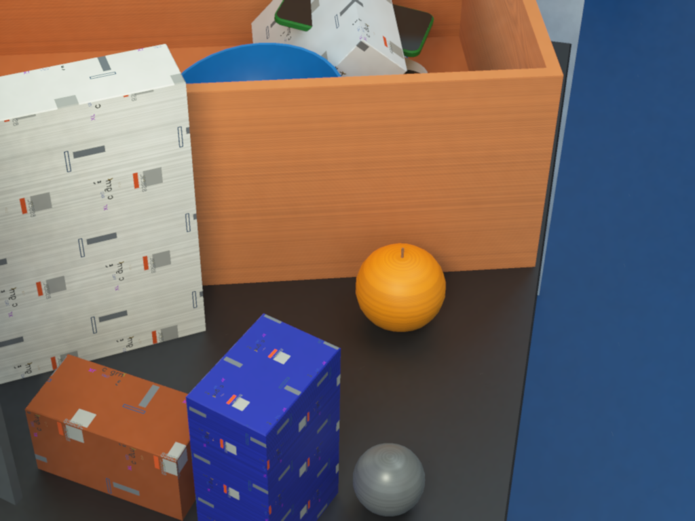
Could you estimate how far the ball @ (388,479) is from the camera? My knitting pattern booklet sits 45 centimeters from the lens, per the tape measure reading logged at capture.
~103.9 centimeters.
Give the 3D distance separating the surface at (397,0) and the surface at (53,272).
~59.5 centimeters.
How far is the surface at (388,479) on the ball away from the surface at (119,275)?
~28.9 centimeters.
